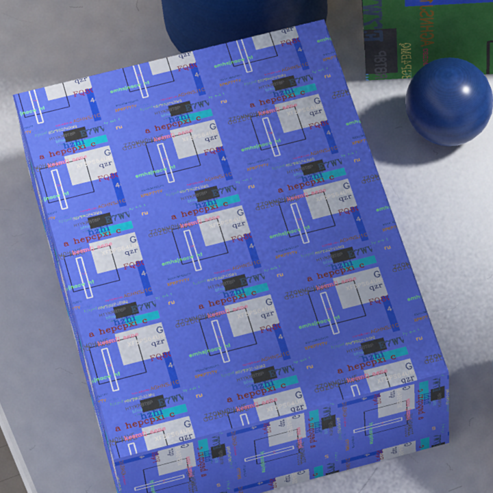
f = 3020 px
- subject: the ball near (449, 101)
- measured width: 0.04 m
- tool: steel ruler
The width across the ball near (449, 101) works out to 0.04 m.
